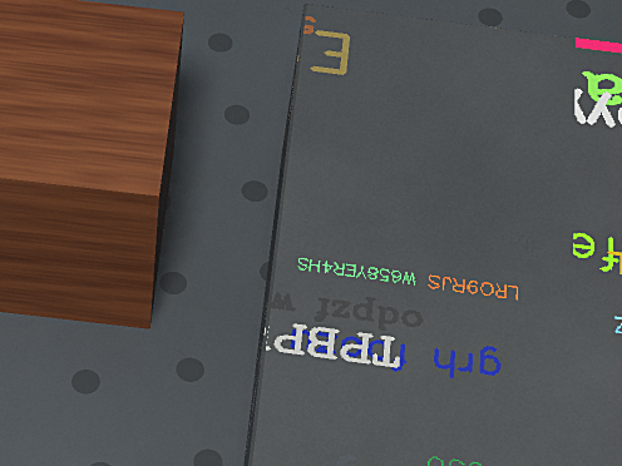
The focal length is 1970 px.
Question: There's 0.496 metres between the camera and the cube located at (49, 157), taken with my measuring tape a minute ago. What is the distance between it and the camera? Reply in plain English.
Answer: According to the information above, 0.496 metres.

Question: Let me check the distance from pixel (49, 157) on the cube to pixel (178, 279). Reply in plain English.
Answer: I get 0.072 metres.

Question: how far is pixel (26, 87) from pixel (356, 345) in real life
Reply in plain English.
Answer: It comes to 0.114 metres.

